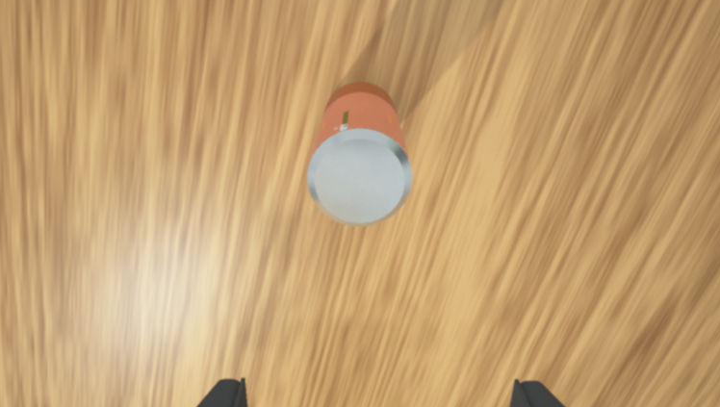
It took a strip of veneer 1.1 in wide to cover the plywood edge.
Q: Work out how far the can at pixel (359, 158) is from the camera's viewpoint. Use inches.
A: roughly 10 in
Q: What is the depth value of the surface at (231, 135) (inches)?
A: roughly 15.3 in
